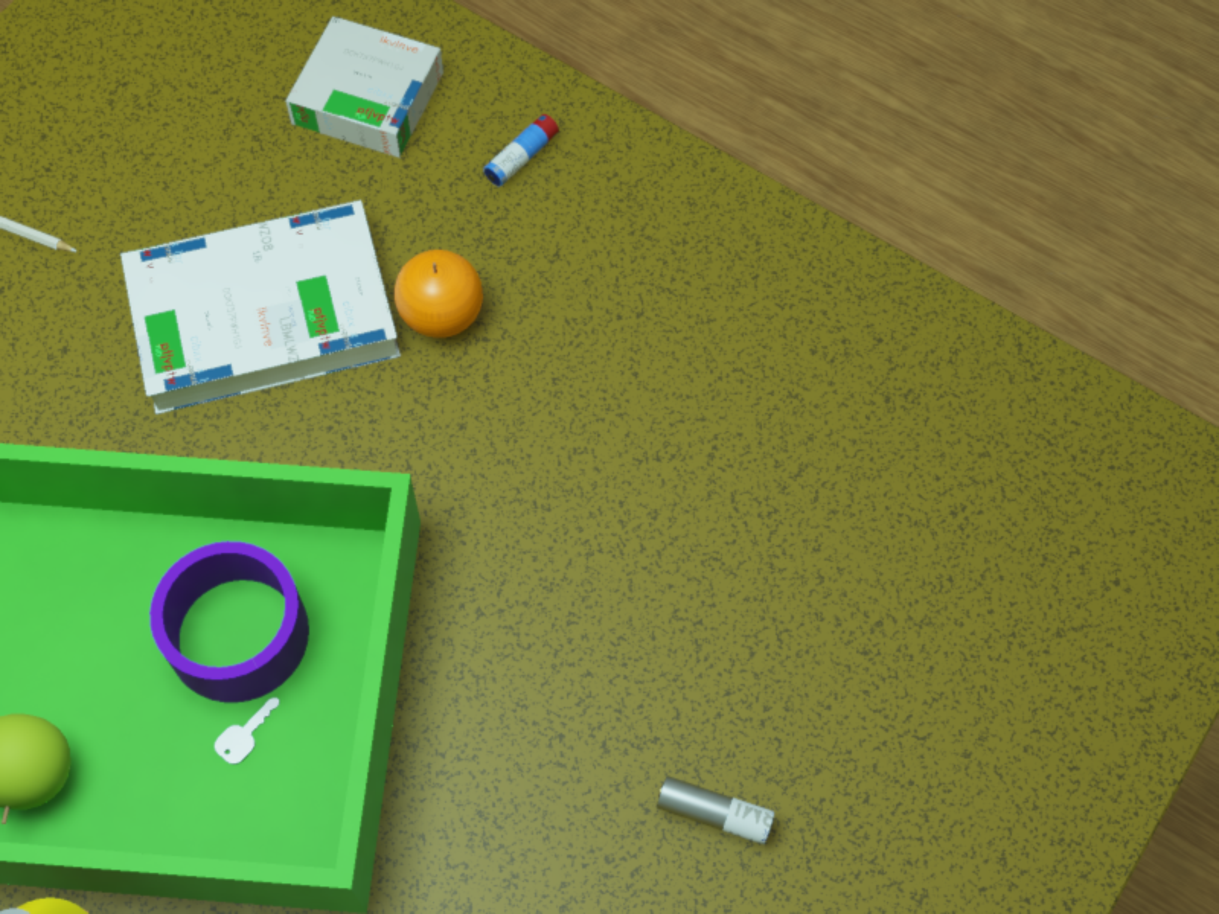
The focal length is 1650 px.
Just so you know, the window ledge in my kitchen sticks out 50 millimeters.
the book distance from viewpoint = 1155 millimeters.
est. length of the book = 173 millimeters.
